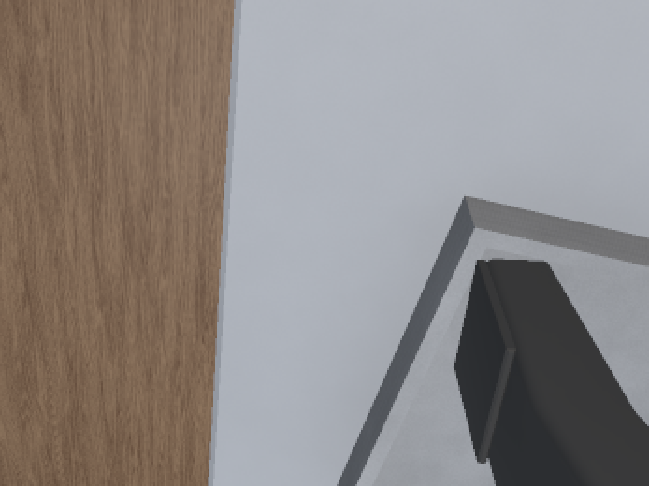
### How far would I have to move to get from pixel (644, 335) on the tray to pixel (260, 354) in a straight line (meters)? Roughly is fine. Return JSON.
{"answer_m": 0.13}

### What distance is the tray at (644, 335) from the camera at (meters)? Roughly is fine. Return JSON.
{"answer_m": 0.27}

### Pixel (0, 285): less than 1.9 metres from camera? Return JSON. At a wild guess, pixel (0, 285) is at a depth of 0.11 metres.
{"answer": true}

